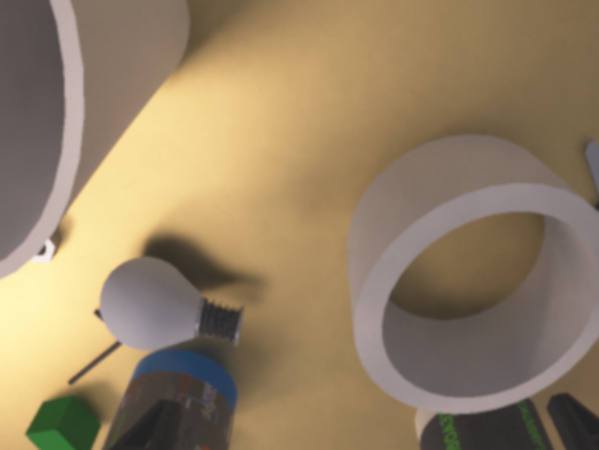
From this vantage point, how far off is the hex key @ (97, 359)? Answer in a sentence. The hex key @ (97, 359) has a depth from the camera of 225 mm.
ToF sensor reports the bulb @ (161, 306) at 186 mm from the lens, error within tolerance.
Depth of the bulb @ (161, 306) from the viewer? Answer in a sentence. Along the camera's viewing axis, the bulb @ (161, 306) is 186 mm out.
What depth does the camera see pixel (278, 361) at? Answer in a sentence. The camera is separated from pixel (278, 361) by 241 mm.
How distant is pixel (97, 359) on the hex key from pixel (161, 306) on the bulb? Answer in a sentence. Pixel (161, 306) on the bulb and pixel (97, 359) on the hex key are 88 mm apart.
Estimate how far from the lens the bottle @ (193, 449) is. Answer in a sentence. The distance between the lens and the bottle @ (193, 449) is 192 mm.
